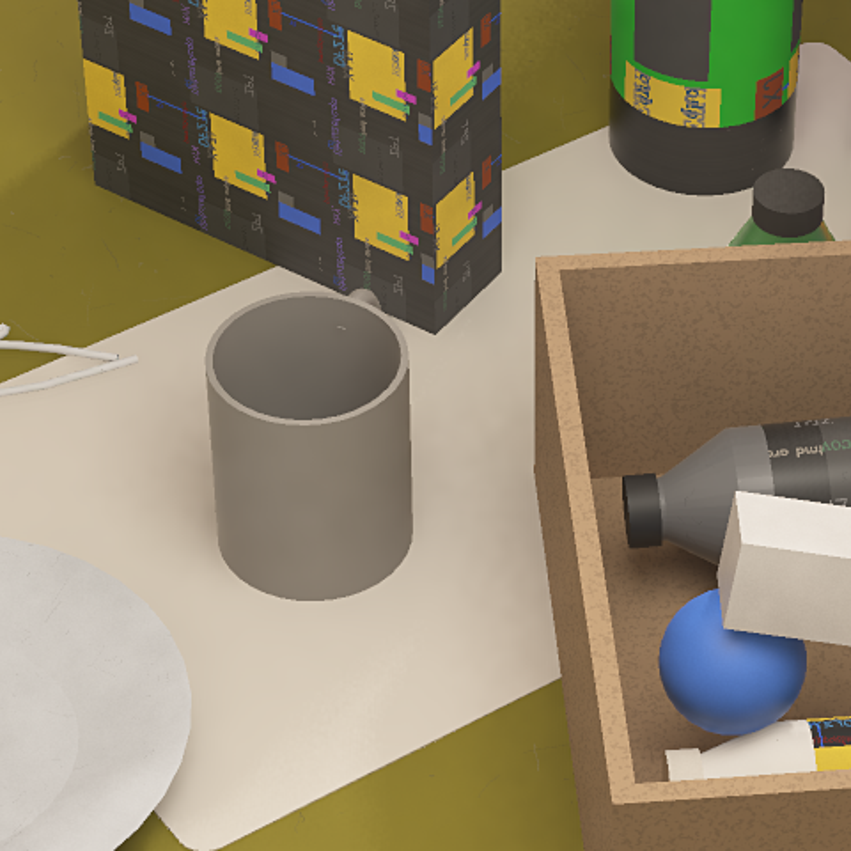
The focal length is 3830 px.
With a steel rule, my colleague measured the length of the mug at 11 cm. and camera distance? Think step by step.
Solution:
Physical span: about 11.0 cm (given)
Edge pixels: (304, 293), (316, 600)
Span in the image = sqrt((316 - 304)^2 + (600 - 293)^2) = 307 px
Depth = focal length * physical span / span in the image = 3830 * 11.0 / 307 = 137.2 cm
